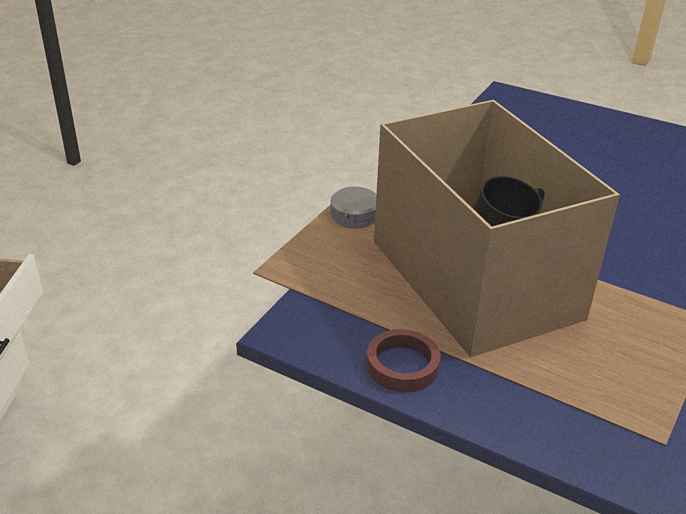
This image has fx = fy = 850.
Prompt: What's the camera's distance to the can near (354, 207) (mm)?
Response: 1434 mm

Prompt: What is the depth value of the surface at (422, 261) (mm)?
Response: 1265 mm

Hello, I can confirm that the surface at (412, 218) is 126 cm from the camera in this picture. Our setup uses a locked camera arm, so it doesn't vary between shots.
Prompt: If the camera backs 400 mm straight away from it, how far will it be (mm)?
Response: 1660 mm

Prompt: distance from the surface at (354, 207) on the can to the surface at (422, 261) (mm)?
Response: 216 mm

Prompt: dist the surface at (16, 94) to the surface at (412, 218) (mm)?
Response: 2848 mm

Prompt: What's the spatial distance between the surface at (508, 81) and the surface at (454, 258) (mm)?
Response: 2772 mm

